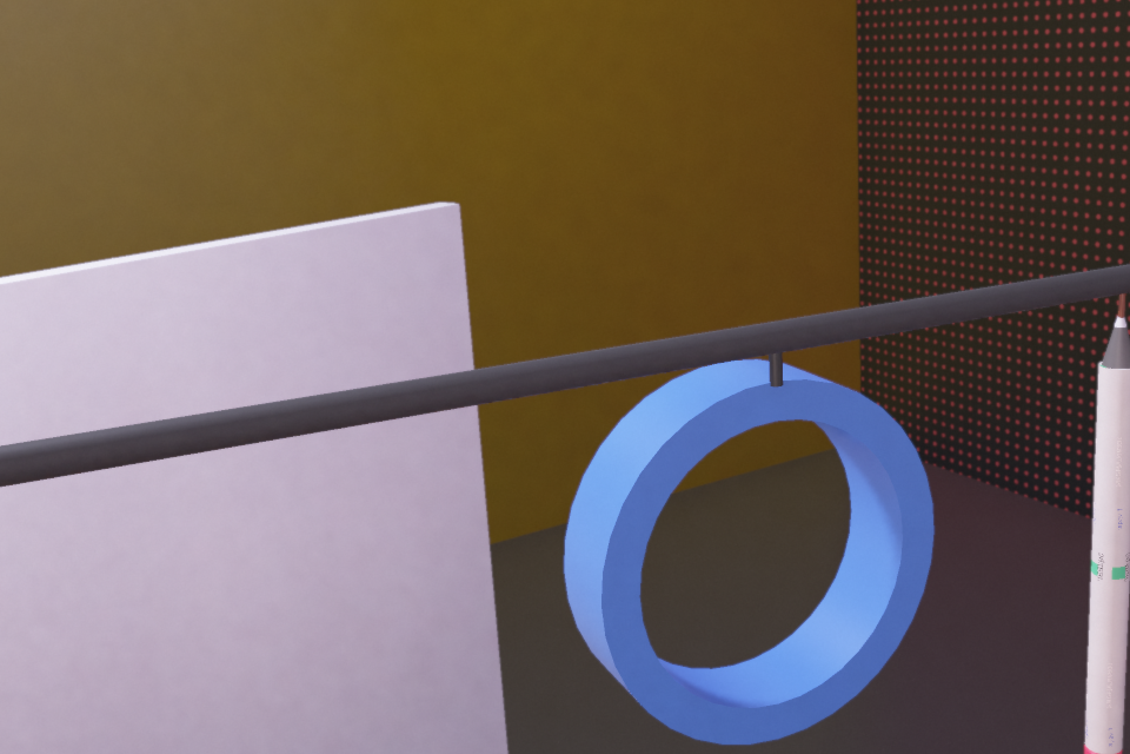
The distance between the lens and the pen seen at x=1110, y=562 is 15 inches.
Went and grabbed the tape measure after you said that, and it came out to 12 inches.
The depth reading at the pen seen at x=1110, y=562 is 12 inches.
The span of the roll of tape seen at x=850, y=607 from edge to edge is 3 inches.
